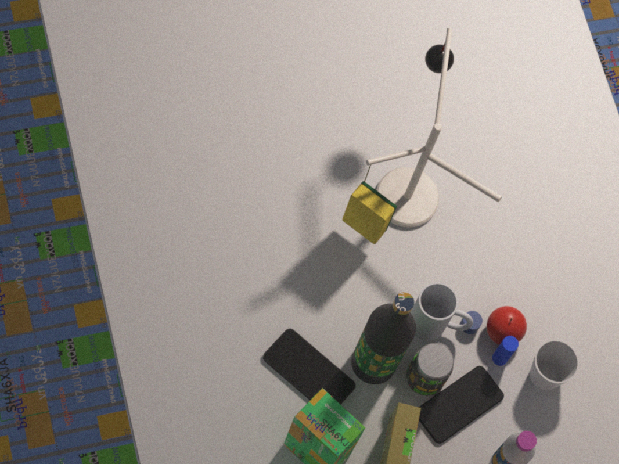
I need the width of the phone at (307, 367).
0.07 metres
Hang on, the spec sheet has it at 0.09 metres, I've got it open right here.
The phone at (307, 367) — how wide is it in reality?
0.09 metres
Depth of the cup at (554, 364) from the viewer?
3.38 metres
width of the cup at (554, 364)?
0.1 metres
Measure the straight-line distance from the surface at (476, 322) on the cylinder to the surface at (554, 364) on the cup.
0.19 metres
